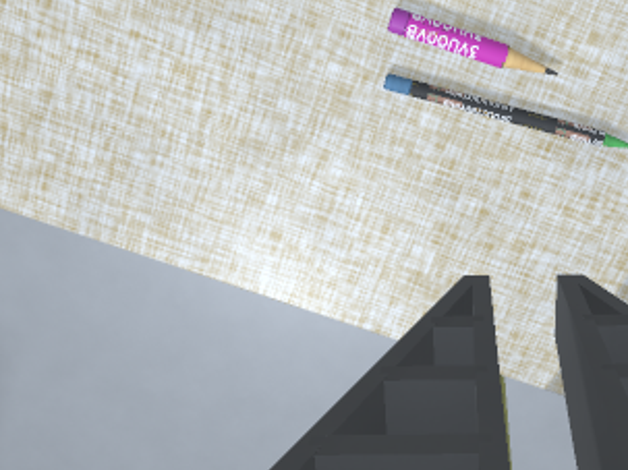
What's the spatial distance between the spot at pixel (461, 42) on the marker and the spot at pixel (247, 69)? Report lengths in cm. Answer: 12 cm
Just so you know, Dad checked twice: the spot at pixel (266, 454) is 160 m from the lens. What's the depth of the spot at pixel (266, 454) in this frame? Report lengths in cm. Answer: That 160 m doesn't fit this picture. I'd estimate 155 cm.
